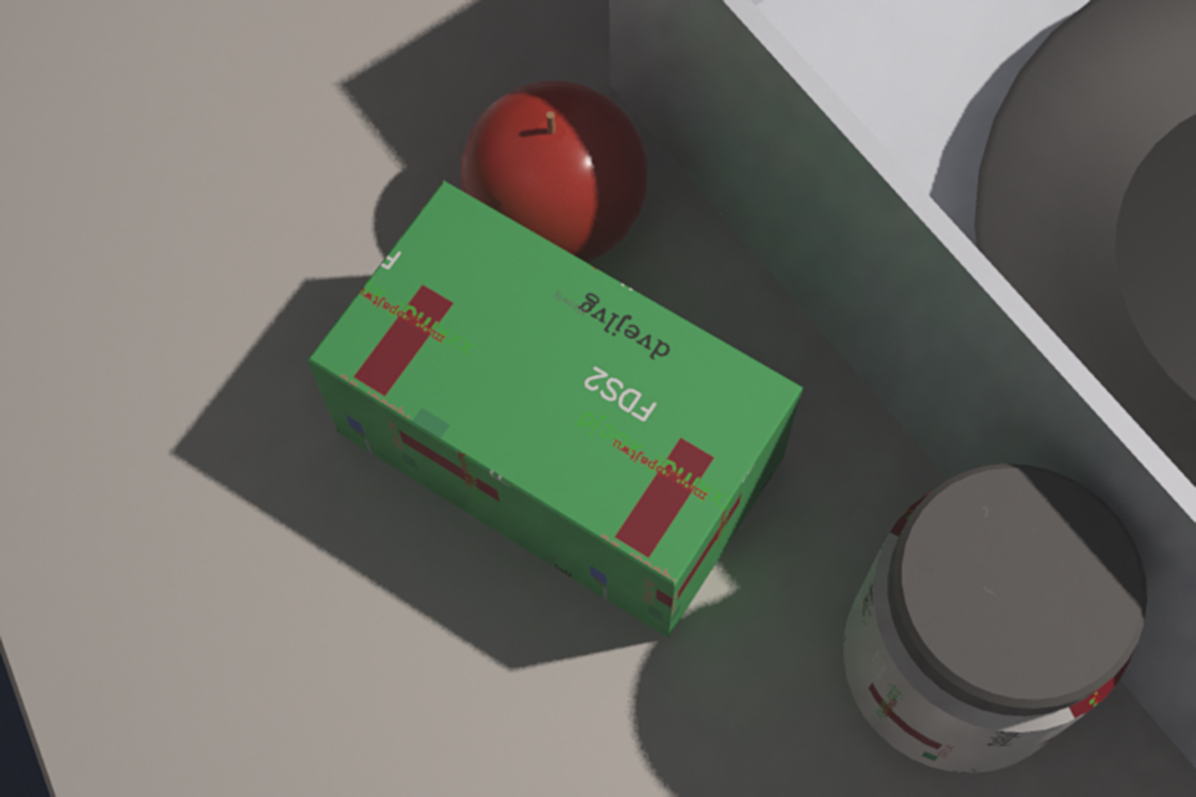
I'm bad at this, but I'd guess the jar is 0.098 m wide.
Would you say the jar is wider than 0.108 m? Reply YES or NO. NO.
